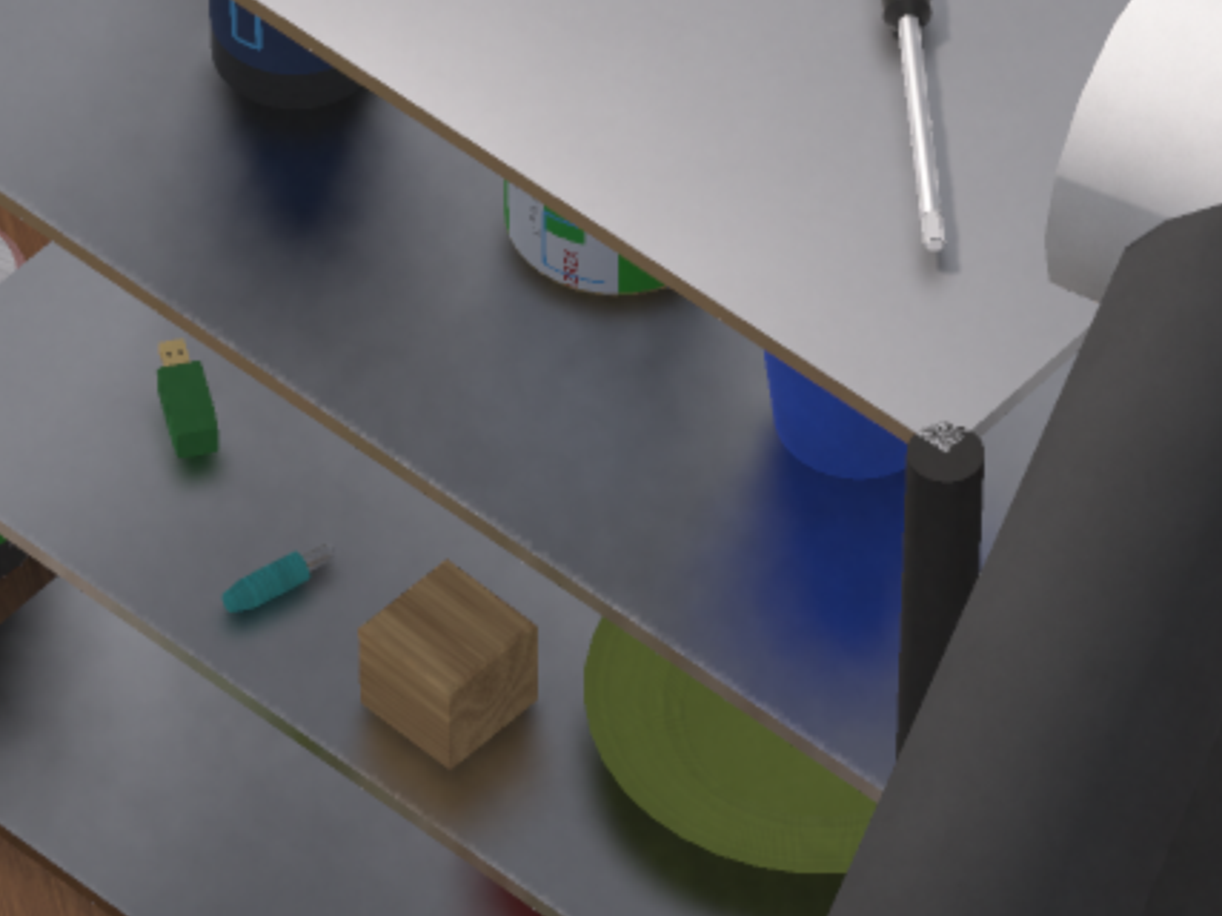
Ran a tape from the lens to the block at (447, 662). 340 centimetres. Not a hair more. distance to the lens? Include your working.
Distance from the camera = 340.0 cm (your figure)
So the depth is 340.0 cm.
